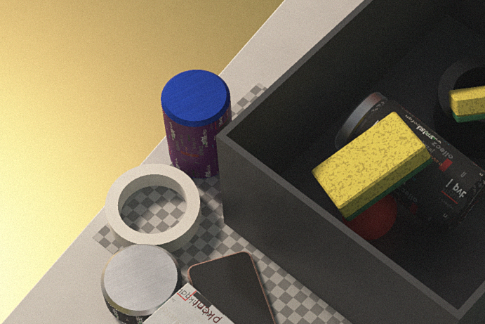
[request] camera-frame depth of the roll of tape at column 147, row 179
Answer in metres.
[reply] About 1.31 m.
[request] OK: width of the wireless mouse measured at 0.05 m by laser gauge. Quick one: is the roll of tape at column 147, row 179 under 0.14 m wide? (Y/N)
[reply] Y.
